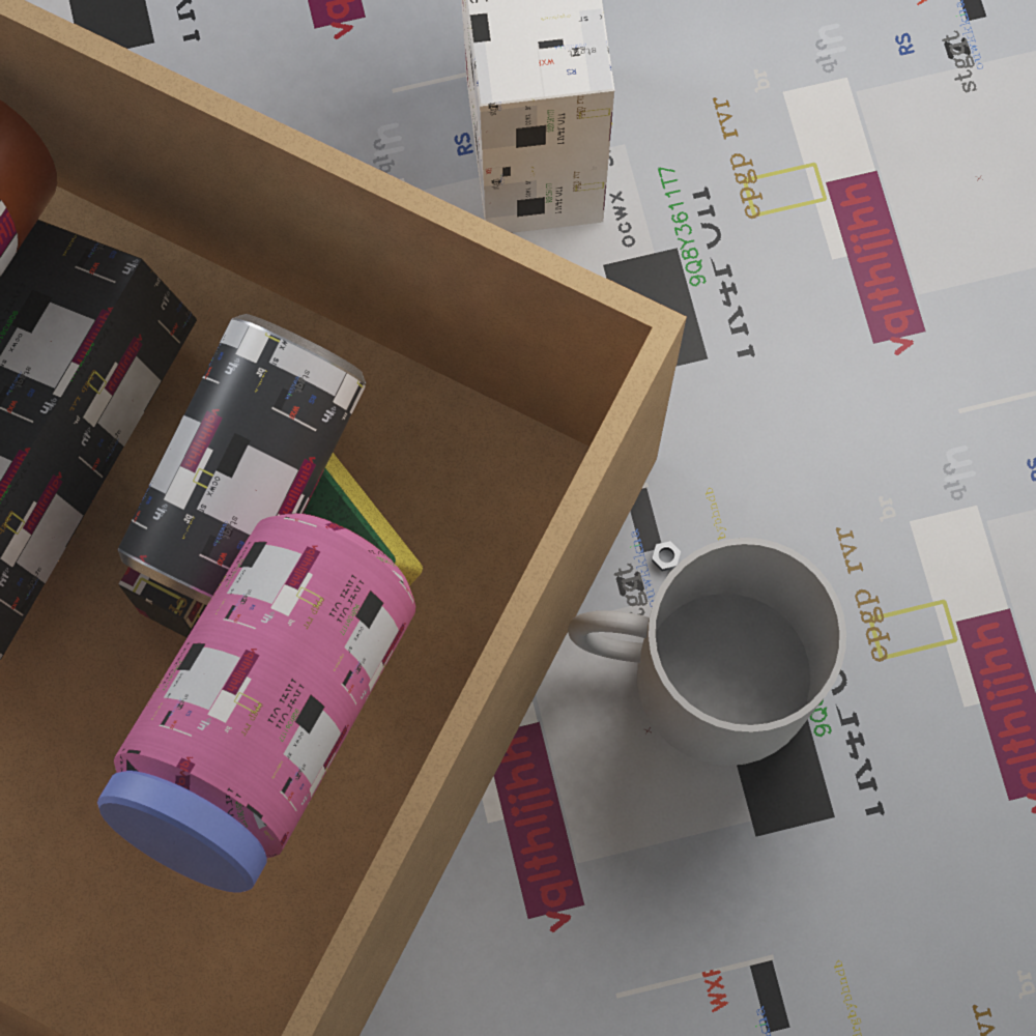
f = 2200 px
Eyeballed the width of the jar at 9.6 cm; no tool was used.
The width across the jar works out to 7.6 cm.
